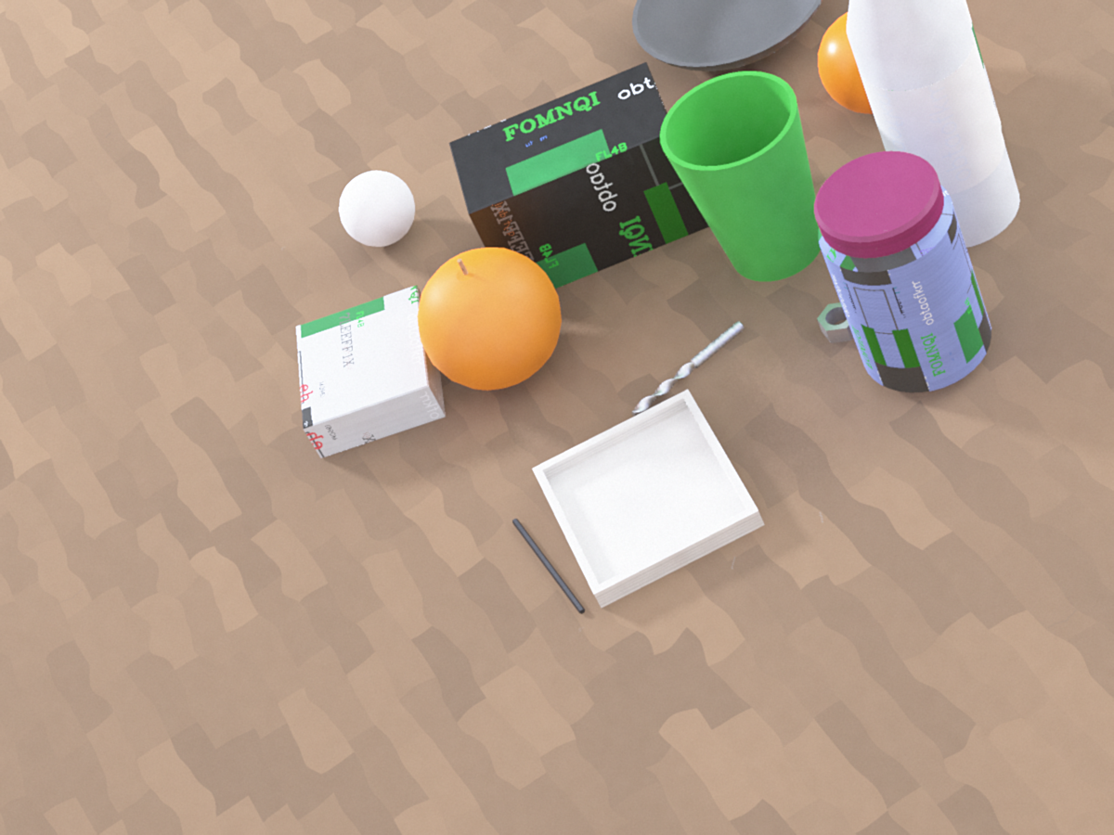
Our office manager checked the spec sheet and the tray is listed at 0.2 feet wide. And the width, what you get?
0.2 feet

